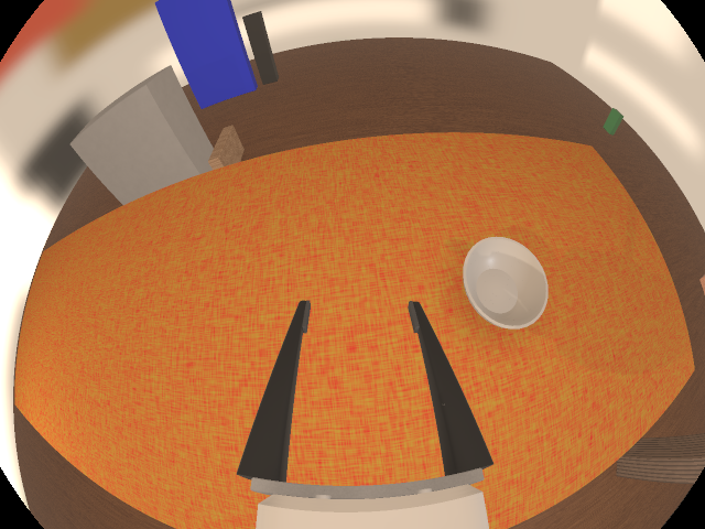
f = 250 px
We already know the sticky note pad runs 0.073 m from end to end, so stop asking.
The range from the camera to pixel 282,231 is 0.304 m.
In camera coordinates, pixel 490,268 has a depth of 0.252 m.
